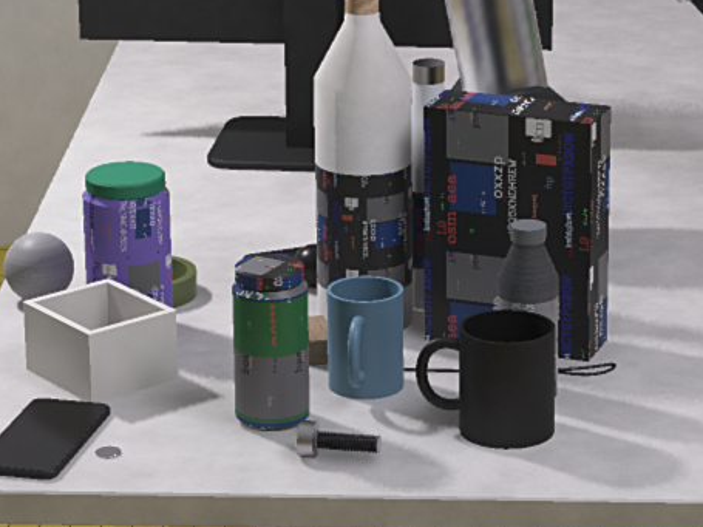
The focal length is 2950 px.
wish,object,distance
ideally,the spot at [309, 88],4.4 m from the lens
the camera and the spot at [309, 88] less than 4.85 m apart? Yes
